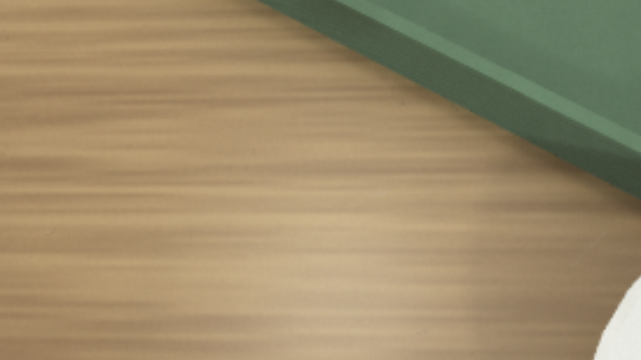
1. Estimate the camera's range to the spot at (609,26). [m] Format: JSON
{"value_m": 0.287}
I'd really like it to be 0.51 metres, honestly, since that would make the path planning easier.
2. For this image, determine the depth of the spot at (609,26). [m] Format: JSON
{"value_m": 0.287}
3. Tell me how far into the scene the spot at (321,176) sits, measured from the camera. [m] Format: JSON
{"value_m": 0.275}
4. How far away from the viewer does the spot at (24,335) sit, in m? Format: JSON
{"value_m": 0.26}
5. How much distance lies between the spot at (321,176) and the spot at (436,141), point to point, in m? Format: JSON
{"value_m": 0.038}
